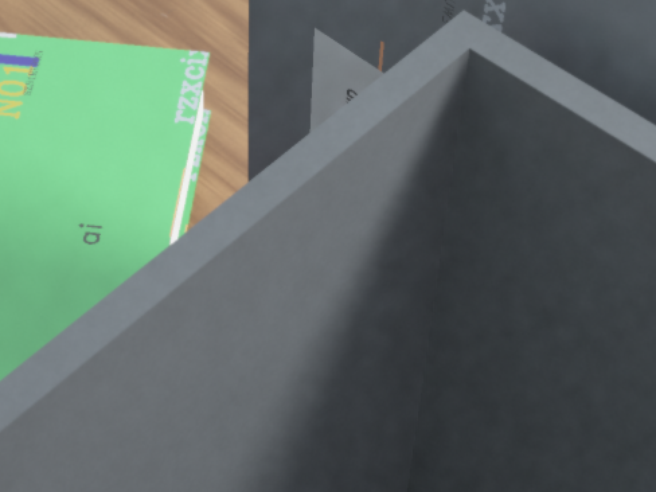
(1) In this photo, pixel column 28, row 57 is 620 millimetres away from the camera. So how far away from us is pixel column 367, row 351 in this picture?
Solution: Depth: 301 millimetres.
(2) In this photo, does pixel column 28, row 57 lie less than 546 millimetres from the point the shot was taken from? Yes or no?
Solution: no
